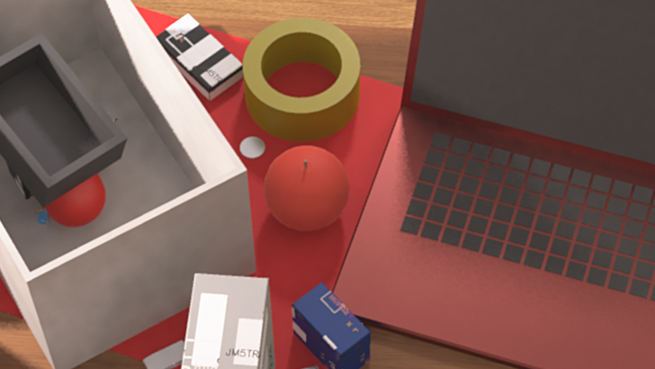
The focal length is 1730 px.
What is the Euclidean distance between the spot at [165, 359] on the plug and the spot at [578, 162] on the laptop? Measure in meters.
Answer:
Approximately 0.4 m
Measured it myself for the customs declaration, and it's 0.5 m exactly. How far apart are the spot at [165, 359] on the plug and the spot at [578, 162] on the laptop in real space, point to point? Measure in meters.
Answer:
0.5 m
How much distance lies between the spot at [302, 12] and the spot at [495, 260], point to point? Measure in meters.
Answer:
Approximately 1.4 m
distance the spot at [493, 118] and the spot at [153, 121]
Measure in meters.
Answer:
Approximately 0.4 m
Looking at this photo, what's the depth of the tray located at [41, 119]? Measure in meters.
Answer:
Approximately 1.8 m
